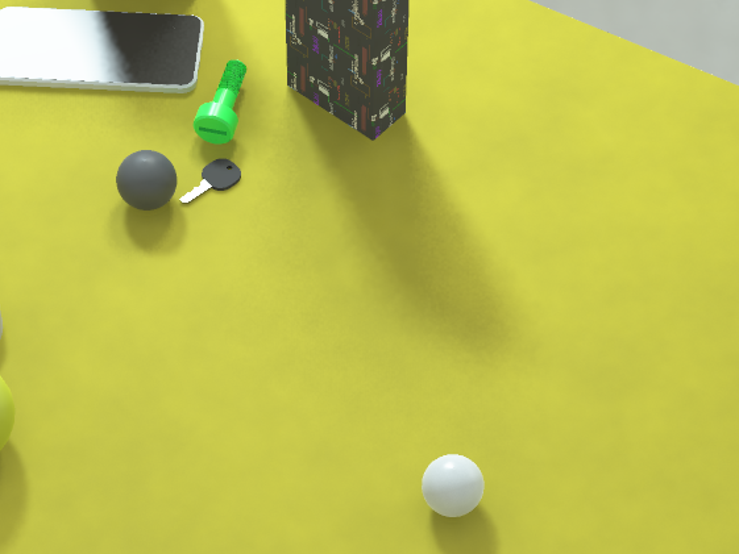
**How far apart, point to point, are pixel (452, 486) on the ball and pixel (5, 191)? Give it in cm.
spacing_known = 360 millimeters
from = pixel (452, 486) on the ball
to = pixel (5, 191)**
36 cm.

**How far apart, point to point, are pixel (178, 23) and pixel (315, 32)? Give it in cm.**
13 cm.

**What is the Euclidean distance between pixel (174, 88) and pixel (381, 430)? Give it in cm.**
29 cm.

